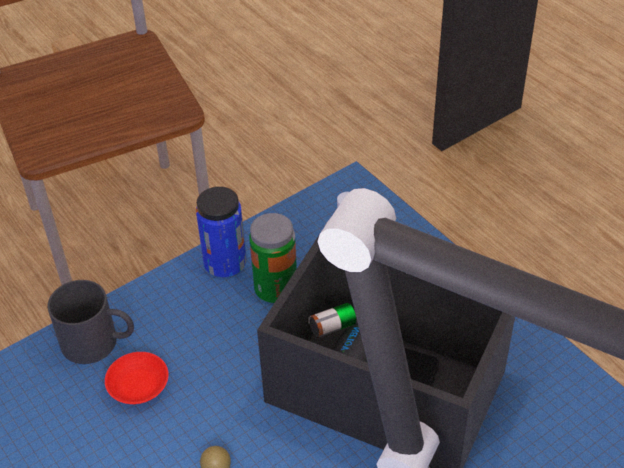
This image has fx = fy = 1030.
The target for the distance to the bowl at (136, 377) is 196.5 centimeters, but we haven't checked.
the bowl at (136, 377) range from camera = 153.5 centimeters
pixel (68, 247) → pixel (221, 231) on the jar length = 122.2 centimeters
